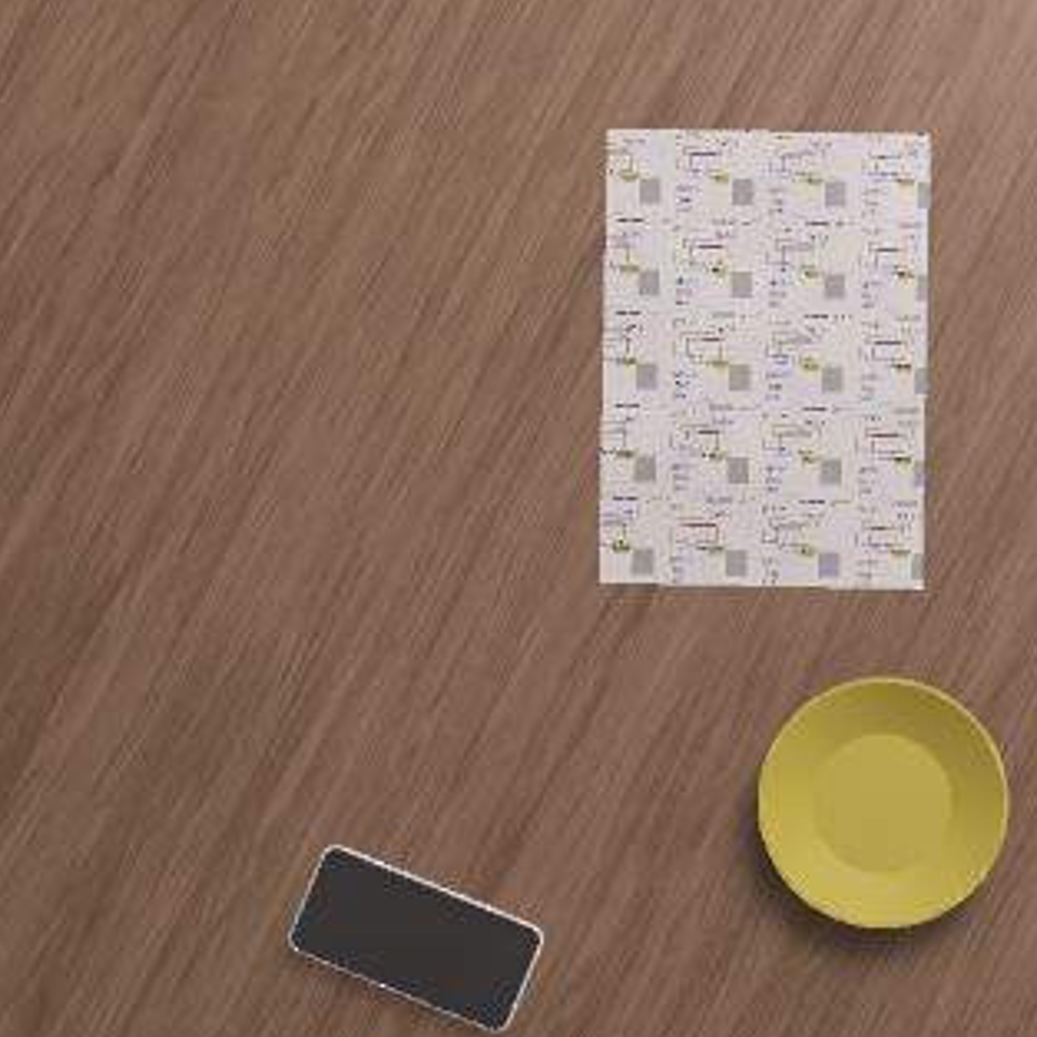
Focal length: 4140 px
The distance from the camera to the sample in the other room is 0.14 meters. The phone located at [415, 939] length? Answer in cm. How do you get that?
Distance ≈ 267.4 cm
Edges: (305, 893), (526, 984)
Size in pixels = √((526 - 305)² + (984 - 893)²) = 239 px
Real size = distance · size in pixels / focal length = 267.4 · 239 / 4140 = 15.4 cm
